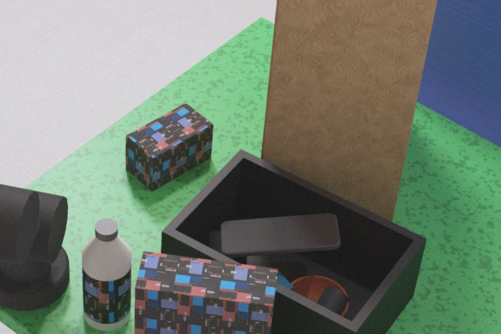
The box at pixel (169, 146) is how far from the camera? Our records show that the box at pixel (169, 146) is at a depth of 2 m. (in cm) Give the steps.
Depth ~ 200.0 cm (given)
There's nothing to calculate: the depth is 200.0 cm.
